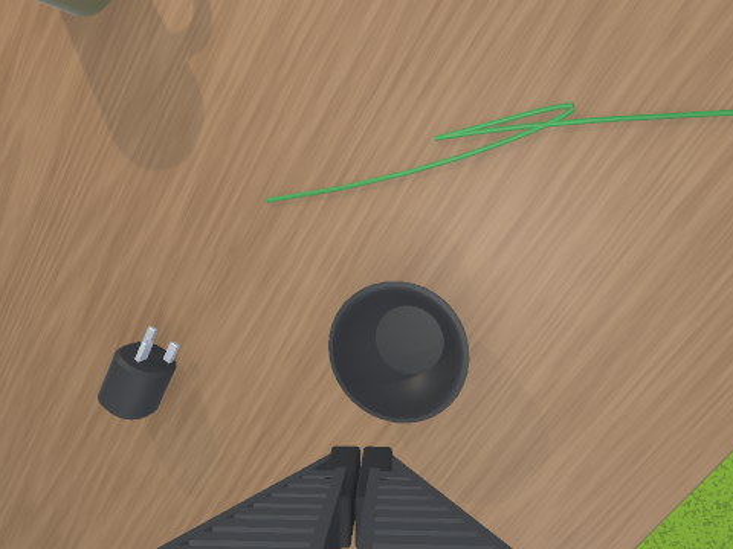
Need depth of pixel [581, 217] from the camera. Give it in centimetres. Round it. approximately 31 centimetres
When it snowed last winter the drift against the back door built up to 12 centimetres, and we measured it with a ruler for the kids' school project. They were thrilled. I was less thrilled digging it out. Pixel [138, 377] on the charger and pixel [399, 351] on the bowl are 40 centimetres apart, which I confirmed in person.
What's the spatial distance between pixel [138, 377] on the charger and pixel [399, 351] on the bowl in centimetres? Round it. 40 centimetres
